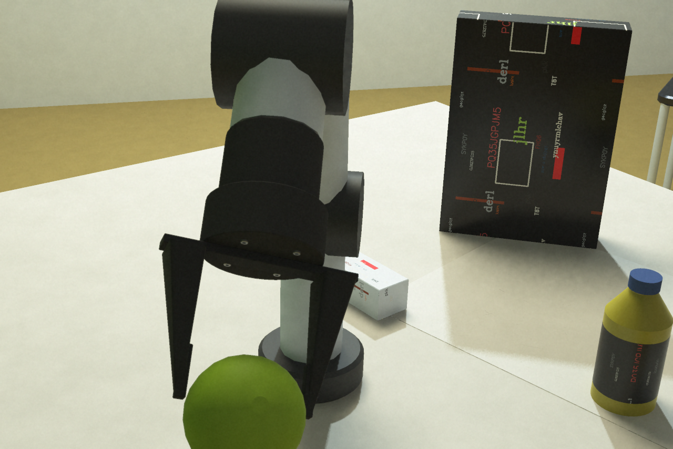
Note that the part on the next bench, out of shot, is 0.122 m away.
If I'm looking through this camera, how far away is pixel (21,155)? 3.458 m from the camera.
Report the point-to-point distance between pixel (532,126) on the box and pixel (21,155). About 2.687 m apart.
